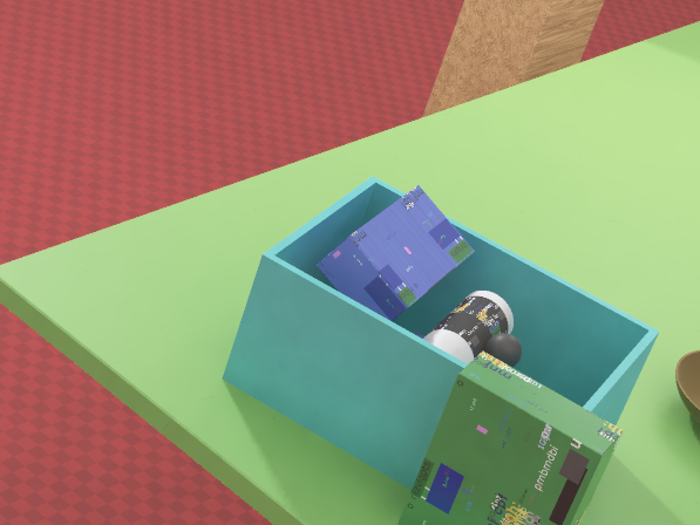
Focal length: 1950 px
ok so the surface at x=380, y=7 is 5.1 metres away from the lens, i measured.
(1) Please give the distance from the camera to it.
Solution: The range from the camera to the surface at x=380, y=7 is 5.1 metres.
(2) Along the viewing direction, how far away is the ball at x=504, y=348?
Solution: The camera sees the ball at x=504, y=348 at a depth of 2.11 metres.
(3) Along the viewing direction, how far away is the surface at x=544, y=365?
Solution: The z-distance from the camera to the surface at x=544, y=365 is 2.26 metres.
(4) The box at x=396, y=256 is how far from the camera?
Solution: The box at x=396, y=256 is at a depth of 2.12 metres.
